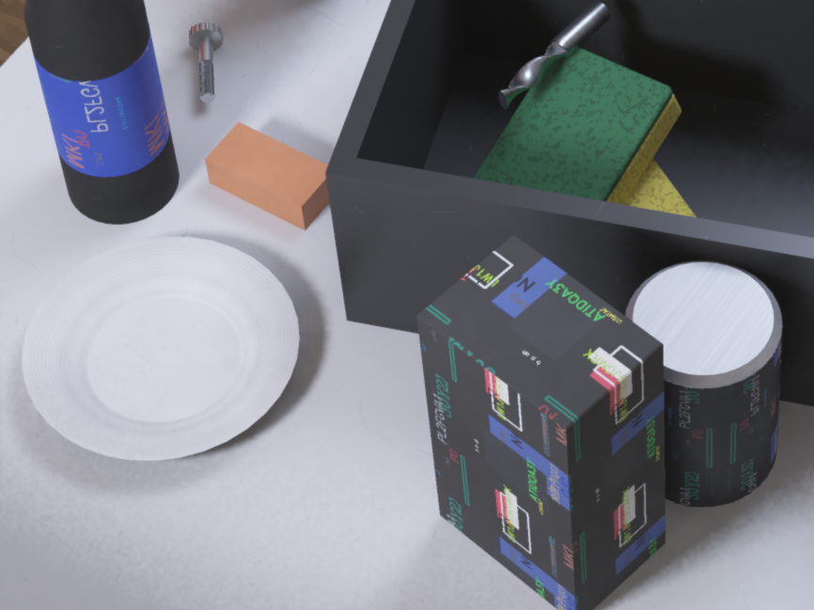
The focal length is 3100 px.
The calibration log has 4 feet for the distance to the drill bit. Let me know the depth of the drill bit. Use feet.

4 feet

